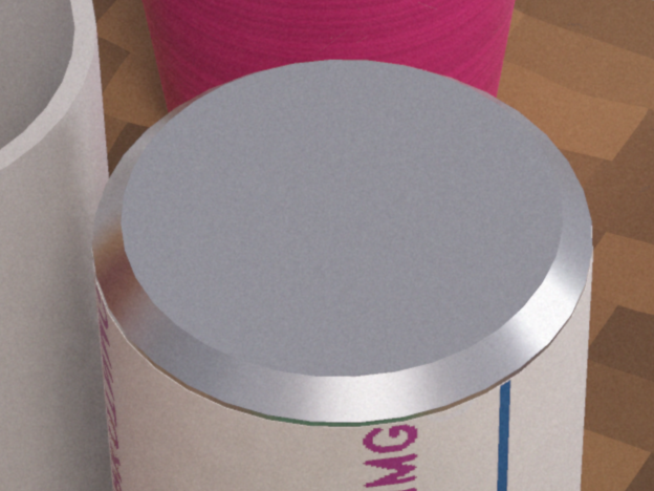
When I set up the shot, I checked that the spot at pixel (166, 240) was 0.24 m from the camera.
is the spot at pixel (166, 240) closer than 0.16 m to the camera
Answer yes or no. no
